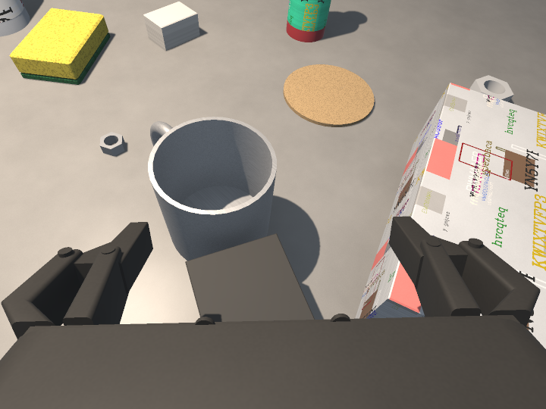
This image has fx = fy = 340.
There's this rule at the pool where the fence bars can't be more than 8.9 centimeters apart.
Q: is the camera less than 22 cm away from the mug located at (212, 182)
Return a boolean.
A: false
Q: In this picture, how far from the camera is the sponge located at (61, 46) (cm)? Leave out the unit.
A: 36
